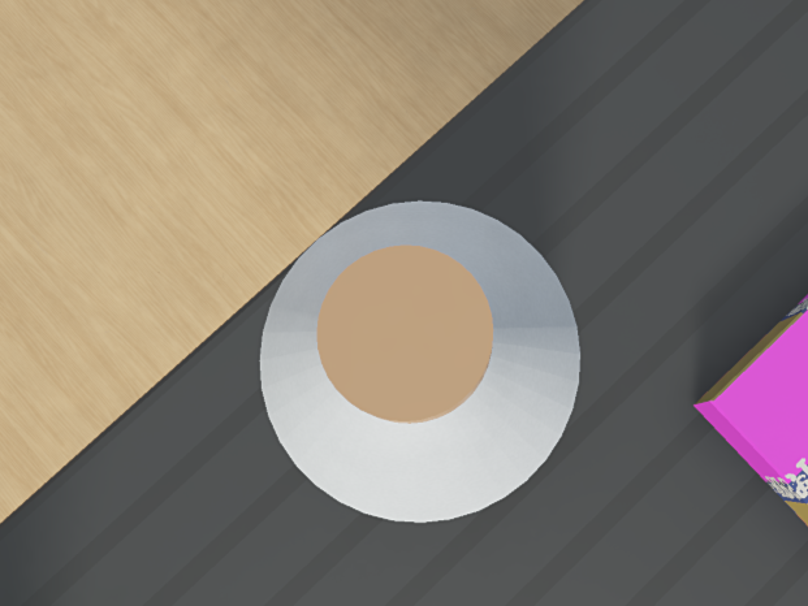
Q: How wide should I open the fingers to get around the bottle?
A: 6.7 cm.
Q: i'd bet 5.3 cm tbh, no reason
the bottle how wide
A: 6.7 cm.
